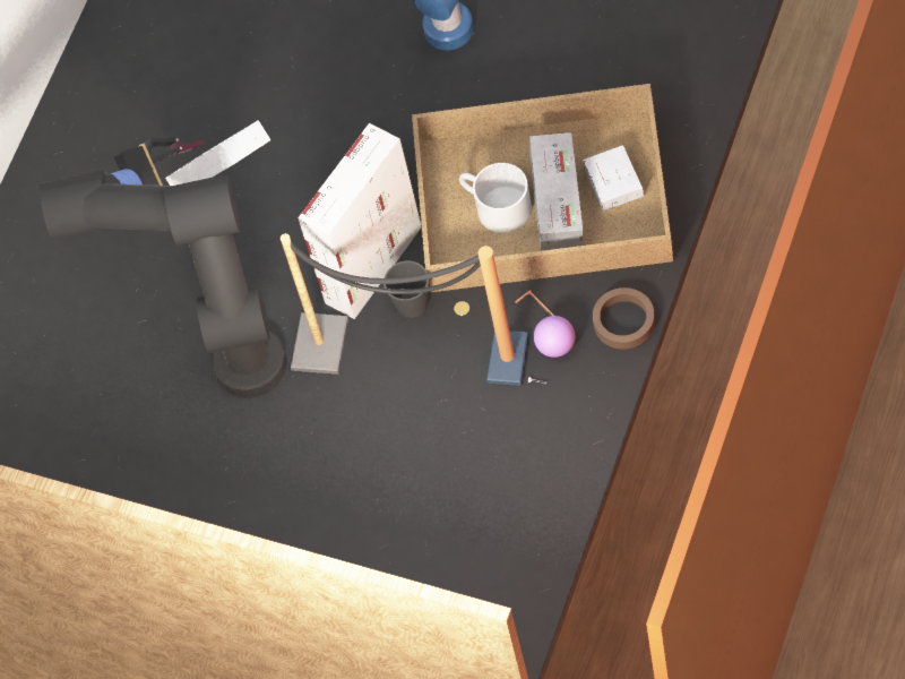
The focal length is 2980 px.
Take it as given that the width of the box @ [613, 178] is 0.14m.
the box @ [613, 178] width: 0.14m
